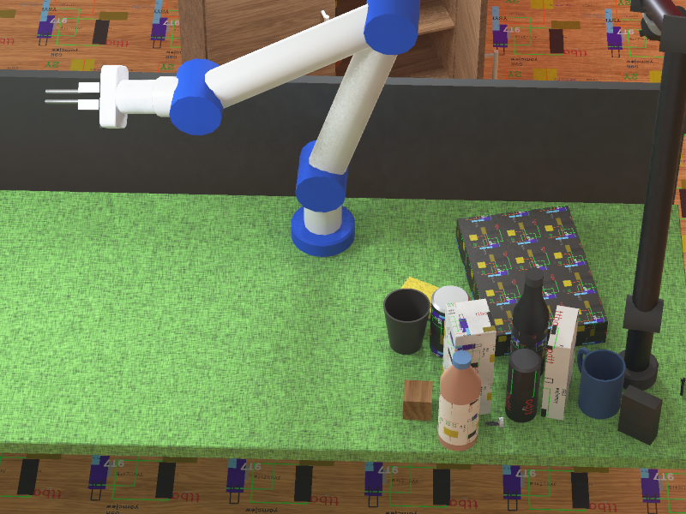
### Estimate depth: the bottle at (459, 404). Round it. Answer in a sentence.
The bottle at (459, 404) sits 3.7 m from the camera.

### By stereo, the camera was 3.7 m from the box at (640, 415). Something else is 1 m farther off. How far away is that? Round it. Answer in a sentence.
It works out to 4.7 m.

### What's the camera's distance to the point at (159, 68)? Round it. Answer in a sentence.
The distance from the camera to the point at (159, 68) is 5.6 m.

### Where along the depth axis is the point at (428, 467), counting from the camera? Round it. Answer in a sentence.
The depth of the point at (428, 467) is 4.7 m.

